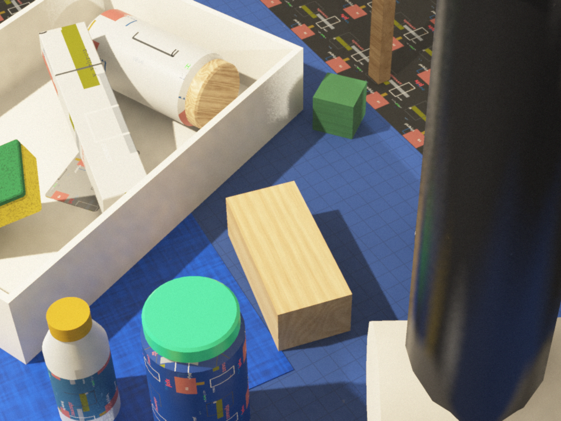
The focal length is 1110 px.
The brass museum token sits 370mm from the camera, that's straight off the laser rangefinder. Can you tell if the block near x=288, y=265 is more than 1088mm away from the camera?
Nope.
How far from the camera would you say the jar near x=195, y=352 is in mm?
708mm.
